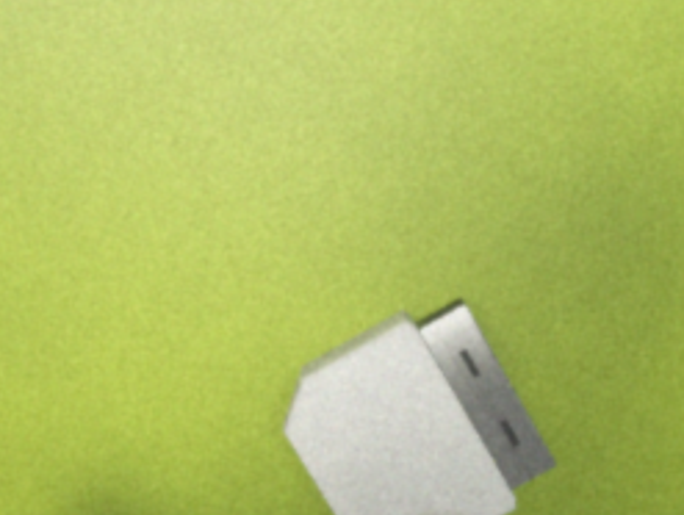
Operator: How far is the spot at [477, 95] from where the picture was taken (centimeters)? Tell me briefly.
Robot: 14.7cm, roughly.
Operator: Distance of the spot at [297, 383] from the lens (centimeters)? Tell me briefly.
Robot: Depth: 15.2cm.
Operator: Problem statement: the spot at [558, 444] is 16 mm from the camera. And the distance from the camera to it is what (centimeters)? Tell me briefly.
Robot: It looks closer to 15.9cm, so I'd double-check that 16 mm.
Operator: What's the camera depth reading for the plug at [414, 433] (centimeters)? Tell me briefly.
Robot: It's roughly 15cm from the lens.
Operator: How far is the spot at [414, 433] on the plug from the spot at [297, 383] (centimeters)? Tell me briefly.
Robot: About 1.8cm, straight-line.
